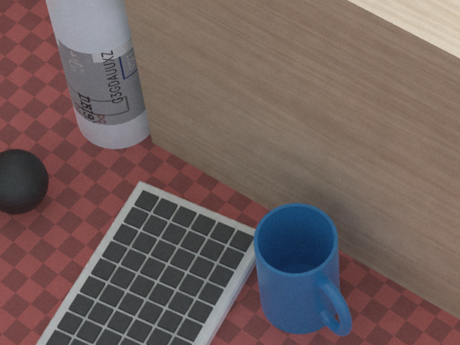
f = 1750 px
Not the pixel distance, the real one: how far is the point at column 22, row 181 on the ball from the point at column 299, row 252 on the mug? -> ~25 cm
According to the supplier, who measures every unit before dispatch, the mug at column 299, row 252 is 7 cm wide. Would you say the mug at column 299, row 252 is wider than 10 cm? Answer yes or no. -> No.
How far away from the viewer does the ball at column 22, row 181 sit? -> It's 158 cm away.
